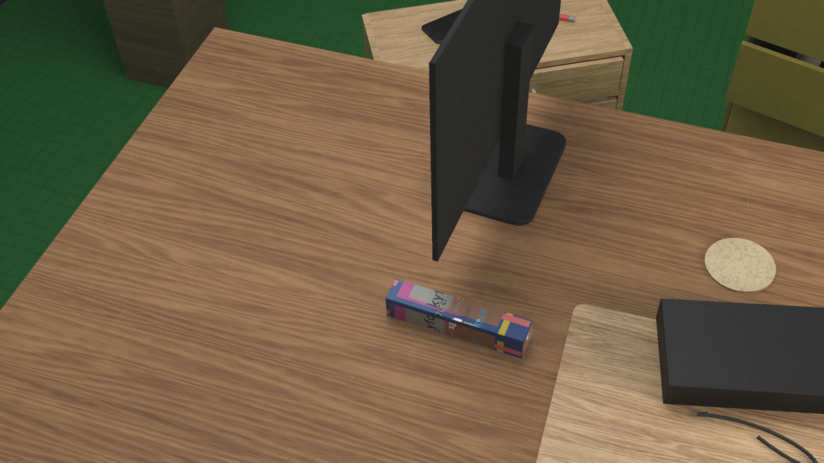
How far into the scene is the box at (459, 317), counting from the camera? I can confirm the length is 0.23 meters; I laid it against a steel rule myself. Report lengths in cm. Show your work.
Physical span = 23.0 cm (your figure)
Edges: (387, 295), (528, 340)
Apparent span = √((528 - 387)² + (340 - 295)²) = 148 px
Focal length ≈ 1010 px
Distance = focal length · physical span / apparent span = 1010 · 23.0 / 148 = 157.0 cm
